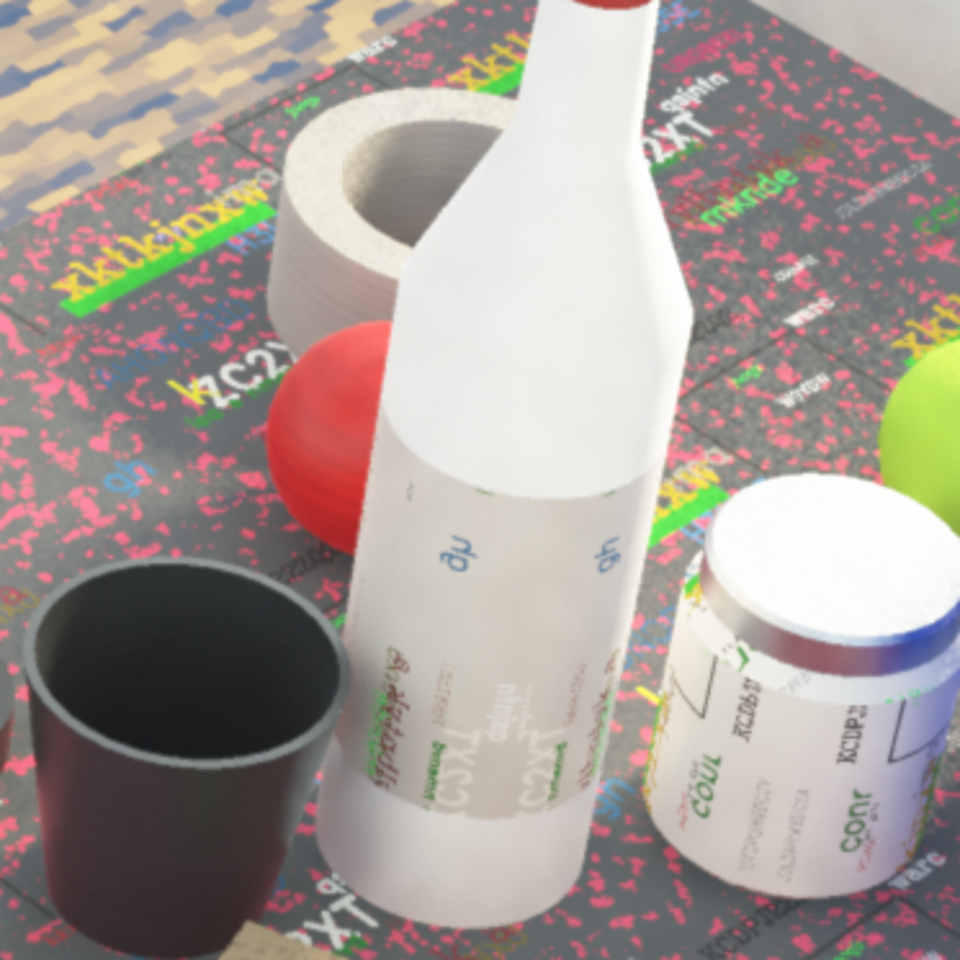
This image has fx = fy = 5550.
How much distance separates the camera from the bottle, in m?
~1.43 metres

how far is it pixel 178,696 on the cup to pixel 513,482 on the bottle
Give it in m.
~0.14 metres

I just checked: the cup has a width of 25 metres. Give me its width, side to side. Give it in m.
25 metres can't be right. It looks like about 0.08 metres.

